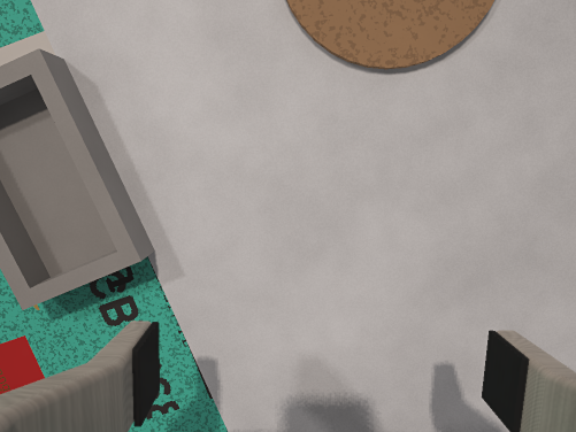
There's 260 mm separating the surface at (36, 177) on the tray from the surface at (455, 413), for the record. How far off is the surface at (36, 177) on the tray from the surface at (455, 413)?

260 mm

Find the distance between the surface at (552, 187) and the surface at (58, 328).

274 mm

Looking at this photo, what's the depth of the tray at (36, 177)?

237 mm

